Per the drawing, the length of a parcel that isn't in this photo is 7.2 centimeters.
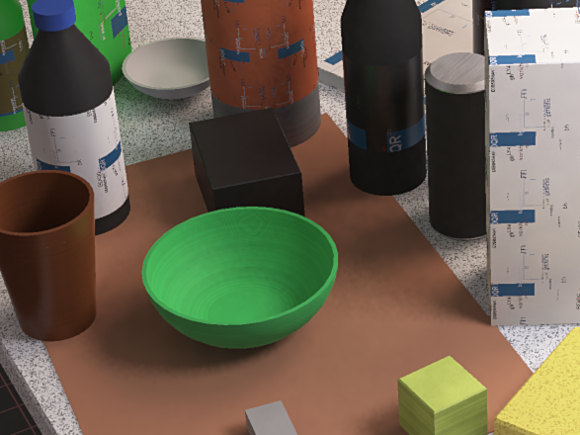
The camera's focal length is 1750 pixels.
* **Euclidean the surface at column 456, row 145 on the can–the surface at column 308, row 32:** 19.3 centimeters
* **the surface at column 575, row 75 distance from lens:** 108.8 centimeters
